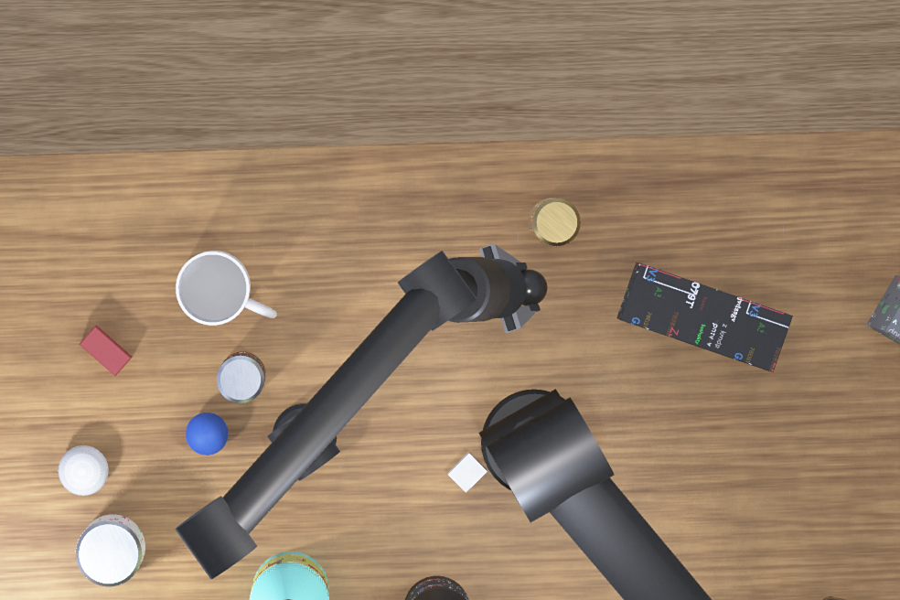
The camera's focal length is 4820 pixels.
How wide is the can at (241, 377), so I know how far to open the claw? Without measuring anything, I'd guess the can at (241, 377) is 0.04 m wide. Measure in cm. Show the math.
Distance ≈ 534.3 cm
Edge pixels: (223, 395), (259, 360)
Size in pixels = √((259 − 223)² + (395 − 360)²) = 50 px
Physical size = distance × size in pixels / focal length = 534.3 × 50 / 4820 = 5.5 cm
